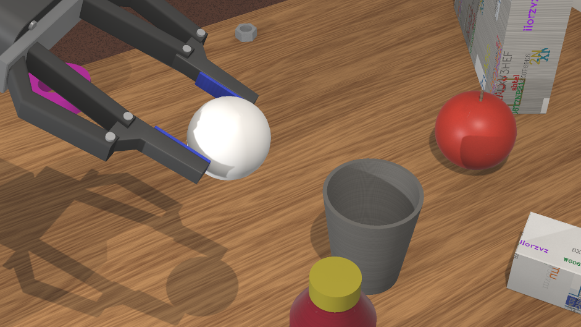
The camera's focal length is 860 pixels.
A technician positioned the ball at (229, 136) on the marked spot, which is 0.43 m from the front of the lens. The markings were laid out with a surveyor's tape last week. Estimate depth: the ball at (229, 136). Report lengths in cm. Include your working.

Distance = 43.0 cm (as stated)
No estimate is needed, so the answer is 43.0 cm.
